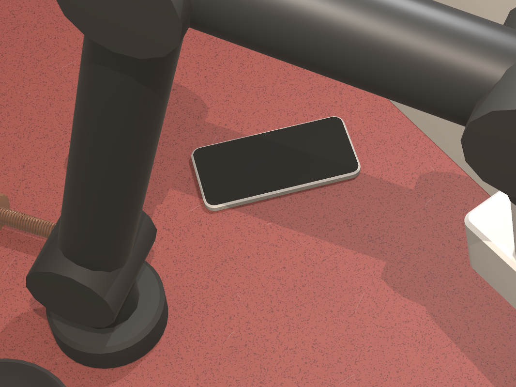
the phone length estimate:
153 millimeters
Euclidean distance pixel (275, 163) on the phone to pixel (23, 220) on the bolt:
241 millimeters
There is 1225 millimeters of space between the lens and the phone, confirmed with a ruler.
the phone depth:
1225 millimeters
